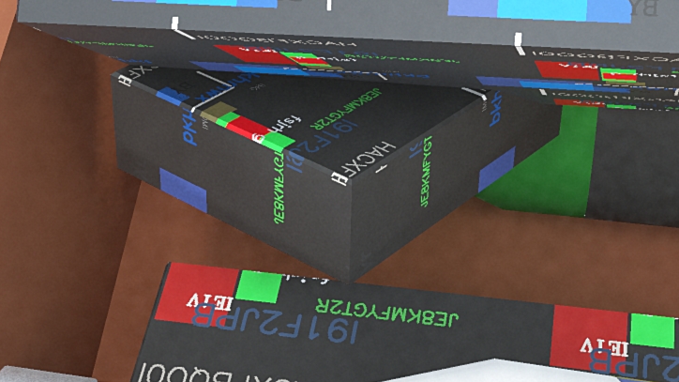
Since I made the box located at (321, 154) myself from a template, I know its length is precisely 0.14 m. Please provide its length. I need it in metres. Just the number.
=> 0.14
